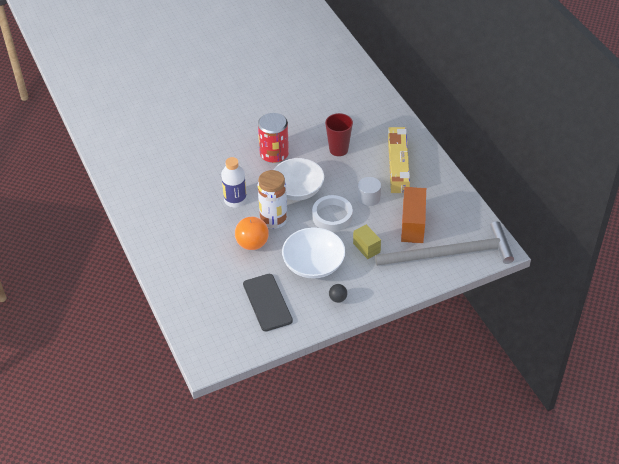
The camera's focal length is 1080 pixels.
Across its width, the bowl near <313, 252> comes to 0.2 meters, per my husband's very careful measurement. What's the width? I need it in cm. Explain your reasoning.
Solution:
Actual size ~ 20.0 cm (your figure)
Answer: 20.0 cm
